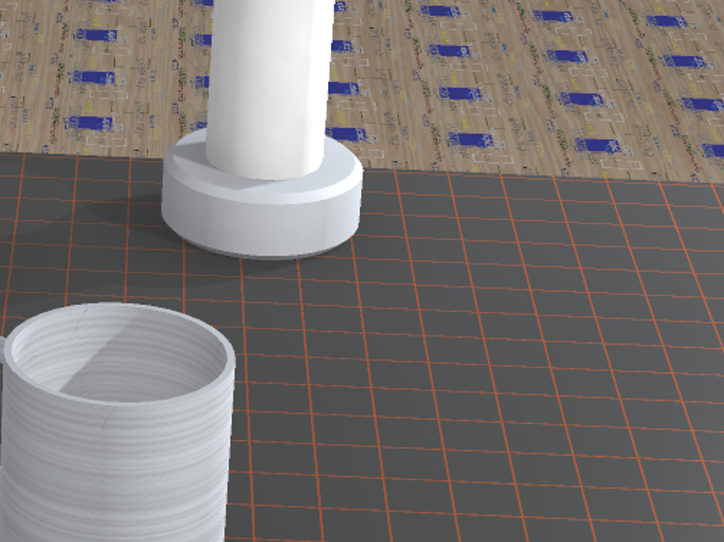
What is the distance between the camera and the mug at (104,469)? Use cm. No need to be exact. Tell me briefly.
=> 106 cm.
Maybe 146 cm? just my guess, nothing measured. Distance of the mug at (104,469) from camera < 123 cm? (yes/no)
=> Yes
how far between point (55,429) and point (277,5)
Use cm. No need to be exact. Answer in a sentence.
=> I'd say 37 cm.
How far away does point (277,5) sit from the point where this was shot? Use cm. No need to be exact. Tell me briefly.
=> Somewhere near 137 cm.
